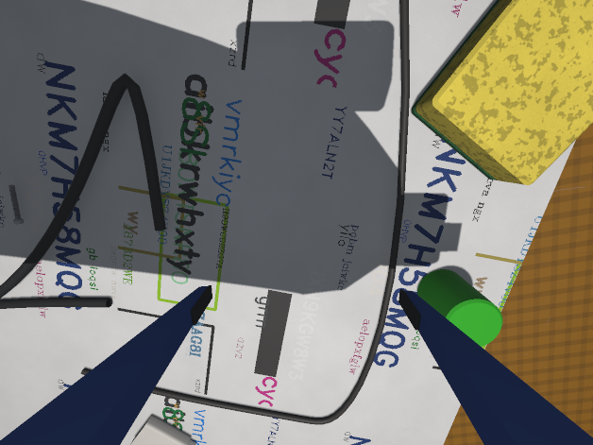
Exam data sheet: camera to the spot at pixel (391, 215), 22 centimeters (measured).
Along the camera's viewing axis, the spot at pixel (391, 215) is 22 centimeters out.
